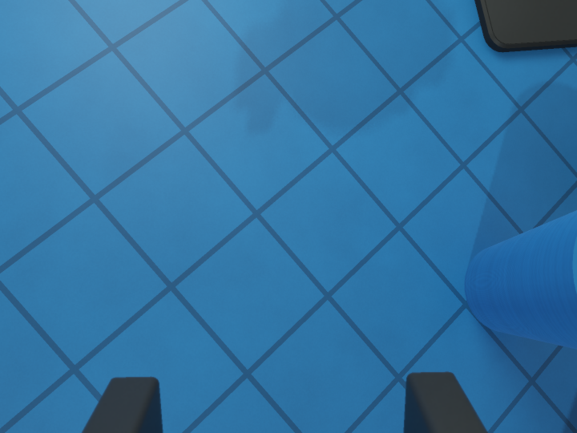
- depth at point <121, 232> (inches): 10.1
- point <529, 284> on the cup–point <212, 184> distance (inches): 6
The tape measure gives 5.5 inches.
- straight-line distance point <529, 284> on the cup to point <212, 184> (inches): 5.5
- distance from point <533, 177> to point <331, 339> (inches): 5.6
